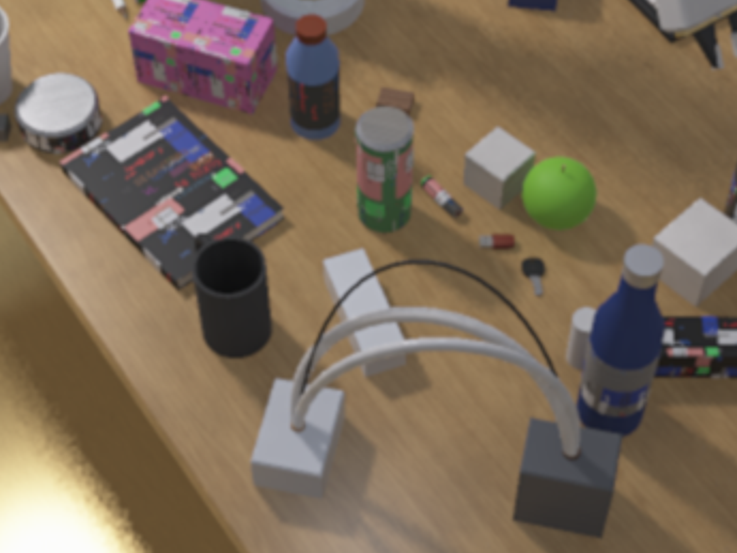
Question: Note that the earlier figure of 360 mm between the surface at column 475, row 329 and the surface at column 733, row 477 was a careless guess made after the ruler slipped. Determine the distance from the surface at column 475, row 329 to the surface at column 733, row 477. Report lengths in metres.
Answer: ~0.33 metres

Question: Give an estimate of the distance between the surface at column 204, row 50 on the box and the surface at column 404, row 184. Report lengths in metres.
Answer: Just about 0.26 metres.

